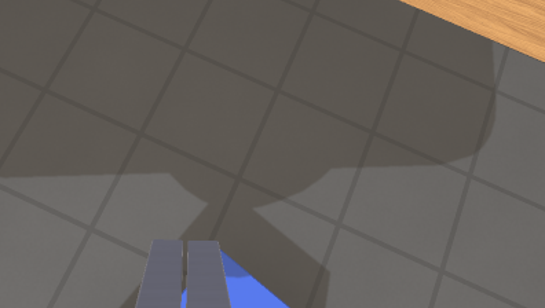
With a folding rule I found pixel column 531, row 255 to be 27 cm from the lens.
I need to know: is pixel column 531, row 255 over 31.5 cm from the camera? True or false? false
